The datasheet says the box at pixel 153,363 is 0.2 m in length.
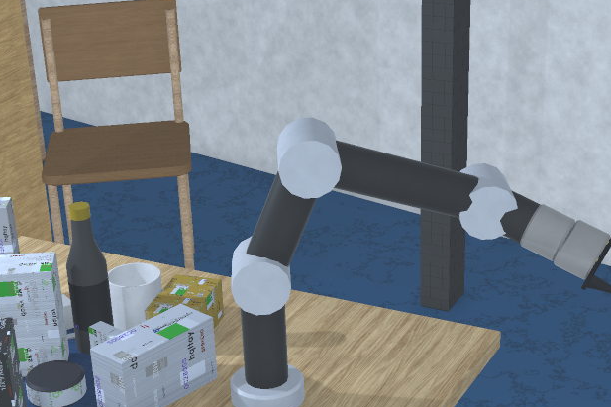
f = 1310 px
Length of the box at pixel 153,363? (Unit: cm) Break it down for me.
Real size = 20.0 cm, as given
So the length is 20.0 cm.
